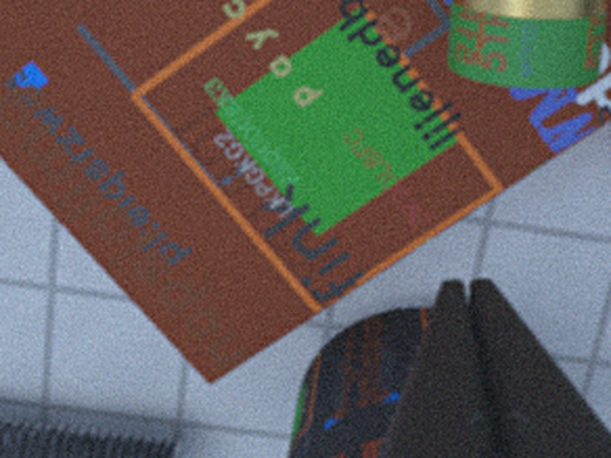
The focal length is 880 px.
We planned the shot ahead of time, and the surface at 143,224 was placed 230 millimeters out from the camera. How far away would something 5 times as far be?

1150 millimeters

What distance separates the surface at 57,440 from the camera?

285 millimeters

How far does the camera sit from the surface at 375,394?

233 millimeters

